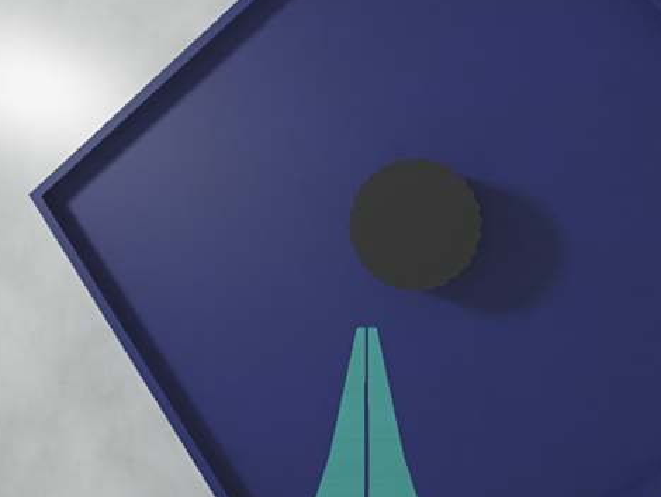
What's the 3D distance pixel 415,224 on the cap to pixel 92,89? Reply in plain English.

Around 214 mm, point to point.

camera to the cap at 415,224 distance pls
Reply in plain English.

Somewhere near 224 mm.

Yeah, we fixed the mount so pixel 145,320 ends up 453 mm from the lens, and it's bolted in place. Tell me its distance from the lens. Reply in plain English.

It's 453 mm away.

